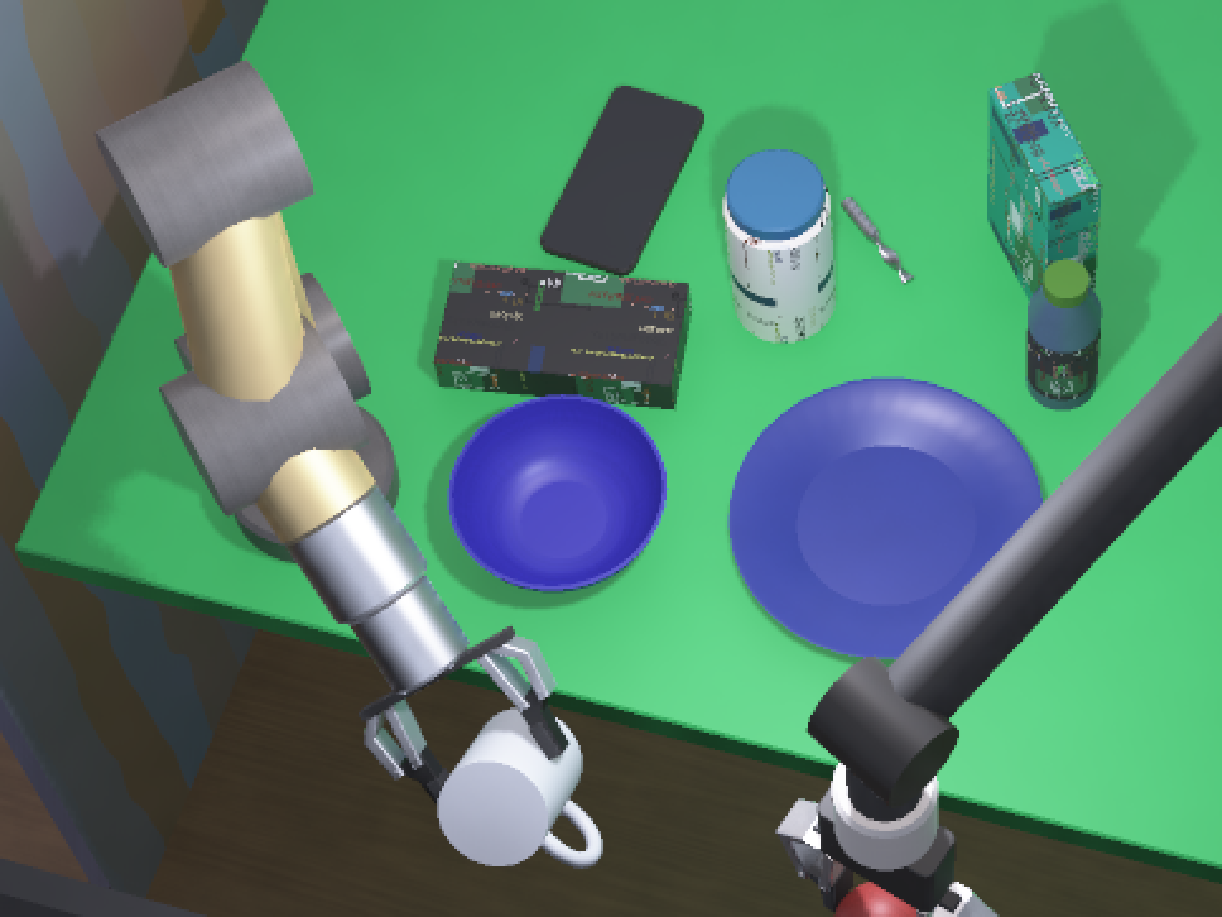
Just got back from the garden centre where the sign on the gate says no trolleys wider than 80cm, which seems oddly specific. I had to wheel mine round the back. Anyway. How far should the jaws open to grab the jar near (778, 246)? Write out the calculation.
Depth ≈ 232.9 cm
Edge pixels: (728, 249), (831, 242)
Apparent size = √((831 − 728)² + (249 − 242)²) = 103 px
Focal length ≈ 3470 px
Actual size = depth × apparent size / focal length = 232.9 × 103 / 3470 = 6.9 cm
